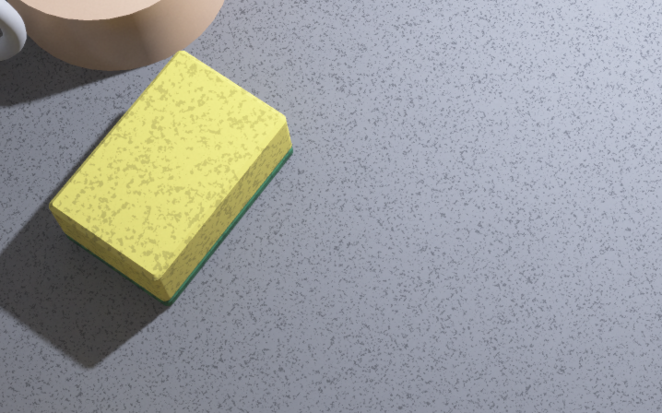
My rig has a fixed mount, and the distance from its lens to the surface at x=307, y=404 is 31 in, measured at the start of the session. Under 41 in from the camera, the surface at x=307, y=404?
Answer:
Yes
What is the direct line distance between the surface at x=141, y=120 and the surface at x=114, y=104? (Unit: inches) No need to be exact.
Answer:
2 in
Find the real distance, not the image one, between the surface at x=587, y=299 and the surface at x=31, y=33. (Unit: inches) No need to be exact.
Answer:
13 in
